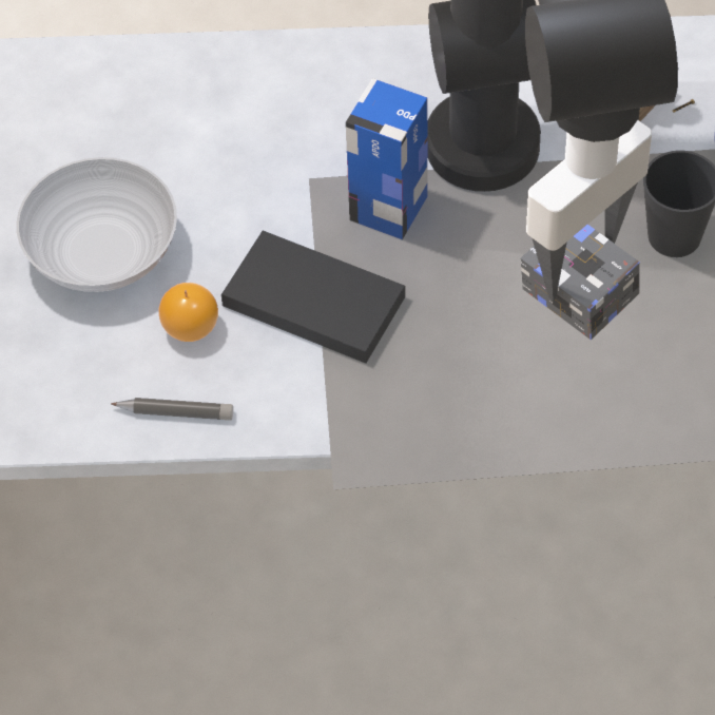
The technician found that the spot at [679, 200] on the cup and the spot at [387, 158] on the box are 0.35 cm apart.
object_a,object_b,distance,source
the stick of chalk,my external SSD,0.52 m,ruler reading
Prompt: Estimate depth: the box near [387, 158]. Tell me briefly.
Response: Around 2.68 m.

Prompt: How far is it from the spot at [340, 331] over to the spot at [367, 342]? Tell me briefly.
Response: approx 0.03 m

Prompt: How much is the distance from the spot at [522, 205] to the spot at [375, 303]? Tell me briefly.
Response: Close to 0.23 m.

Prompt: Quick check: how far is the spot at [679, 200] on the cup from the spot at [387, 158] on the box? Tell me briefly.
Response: That 0.35 cm doesn't fit this picture. I'd estimate 0.35 m.

